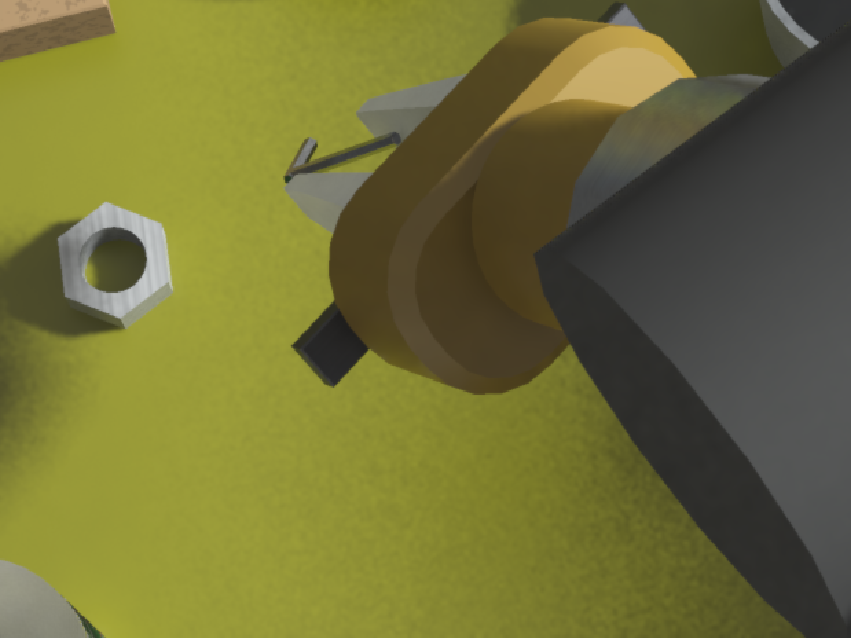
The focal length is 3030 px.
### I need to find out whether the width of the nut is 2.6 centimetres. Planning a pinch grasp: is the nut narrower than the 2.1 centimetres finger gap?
no

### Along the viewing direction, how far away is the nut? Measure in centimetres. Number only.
93.8

